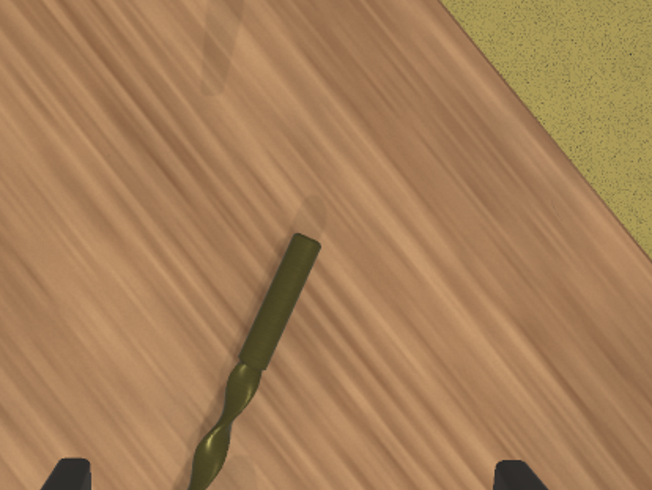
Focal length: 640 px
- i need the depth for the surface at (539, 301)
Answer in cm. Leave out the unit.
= 23.3
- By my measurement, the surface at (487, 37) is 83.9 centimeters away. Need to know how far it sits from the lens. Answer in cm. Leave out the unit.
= 83.9
